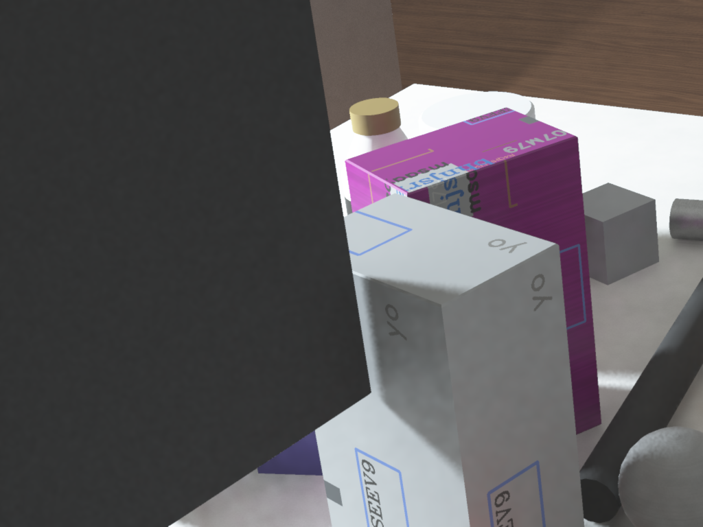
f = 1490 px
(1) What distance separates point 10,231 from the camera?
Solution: 47.9 centimetres.
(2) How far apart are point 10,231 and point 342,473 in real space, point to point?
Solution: 24.6 centimetres.
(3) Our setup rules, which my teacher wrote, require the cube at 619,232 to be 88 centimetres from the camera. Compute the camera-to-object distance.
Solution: 92.1 centimetres.
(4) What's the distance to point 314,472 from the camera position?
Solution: 78 centimetres.
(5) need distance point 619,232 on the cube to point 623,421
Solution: 21 centimetres.
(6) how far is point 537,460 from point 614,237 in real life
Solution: 31.9 centimetres.
